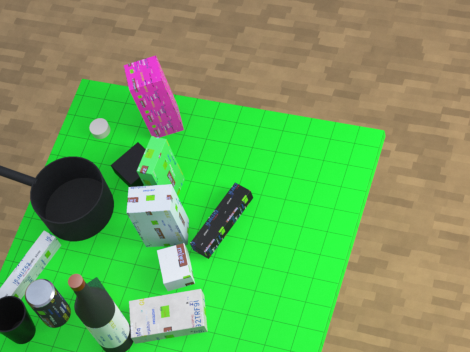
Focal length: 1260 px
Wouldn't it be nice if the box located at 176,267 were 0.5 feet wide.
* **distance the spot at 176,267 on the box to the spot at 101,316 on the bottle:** 0.8 feet.
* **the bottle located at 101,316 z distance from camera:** 8.3 feet.
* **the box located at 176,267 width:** 0.2 feet.
